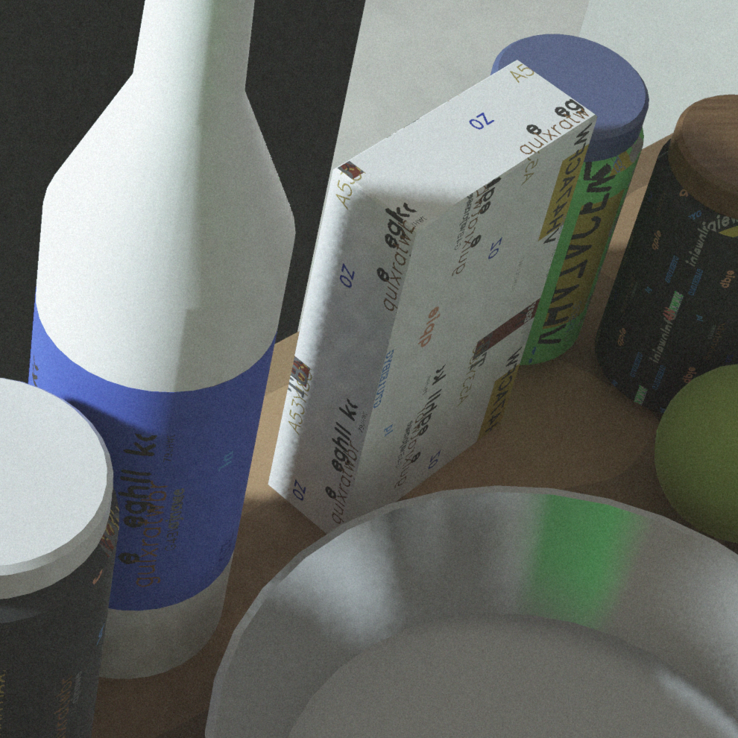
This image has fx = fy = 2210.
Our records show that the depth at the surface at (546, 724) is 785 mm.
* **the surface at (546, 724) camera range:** 785 mm
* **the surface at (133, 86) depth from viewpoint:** 623 mm
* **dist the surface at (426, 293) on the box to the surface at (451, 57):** 1666 mm
